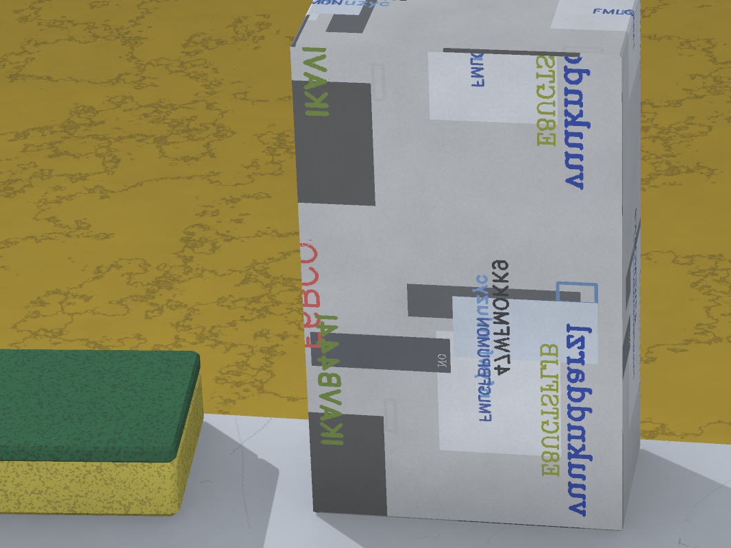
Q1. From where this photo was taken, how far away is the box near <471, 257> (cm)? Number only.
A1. 107.3

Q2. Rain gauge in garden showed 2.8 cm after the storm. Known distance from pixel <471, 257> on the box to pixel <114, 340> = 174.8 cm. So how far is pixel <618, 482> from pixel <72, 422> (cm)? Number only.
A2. 18.6

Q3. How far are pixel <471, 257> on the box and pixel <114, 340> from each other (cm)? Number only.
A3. 174.8

